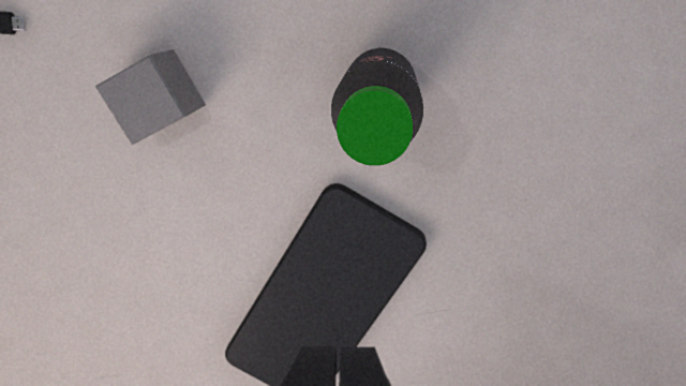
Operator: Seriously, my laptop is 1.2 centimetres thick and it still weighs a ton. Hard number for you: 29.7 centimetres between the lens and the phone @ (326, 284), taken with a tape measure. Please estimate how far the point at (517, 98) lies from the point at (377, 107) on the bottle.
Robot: It comes to 11.7 centimetres.
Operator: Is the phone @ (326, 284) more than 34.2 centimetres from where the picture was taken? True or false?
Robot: False.
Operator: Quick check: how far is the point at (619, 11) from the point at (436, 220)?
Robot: 12.5 centimetres
